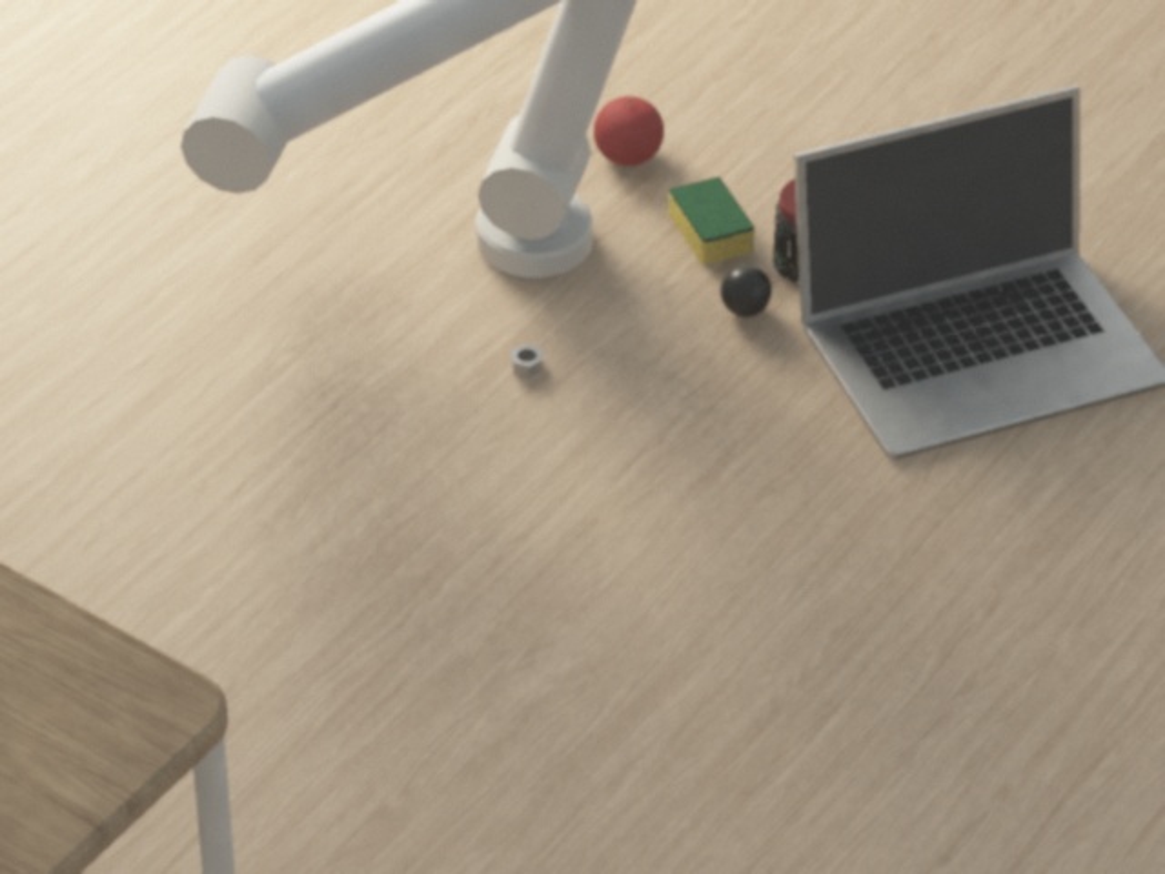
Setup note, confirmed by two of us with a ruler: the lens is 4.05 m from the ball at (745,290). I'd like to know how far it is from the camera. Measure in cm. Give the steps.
Depth = 405.0 cm (your figure)
There's nothing to calculate: the depth is 405.0 cm.
